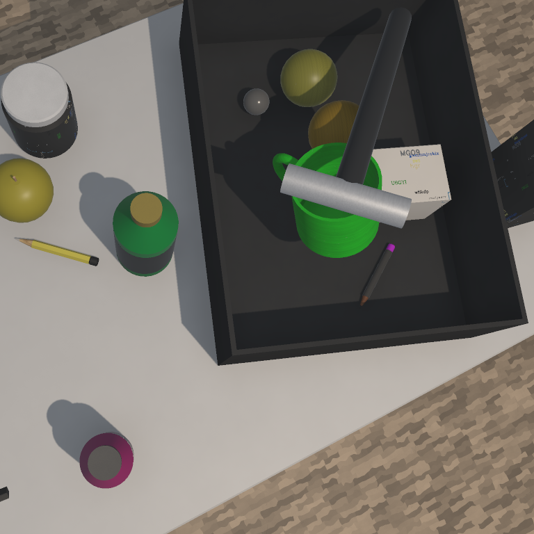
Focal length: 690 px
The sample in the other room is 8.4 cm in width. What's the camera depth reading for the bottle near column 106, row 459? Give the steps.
True span ≈ 5.2 cm
Edge pixels: (86, 480), (127, 439)
Span in the image = √((127 - 86)² + (480 - 439)²) = 58 px
Distance from the camera = focal length × true span / span in the image = 690 × 5.2 / 58 = 61.9 cm
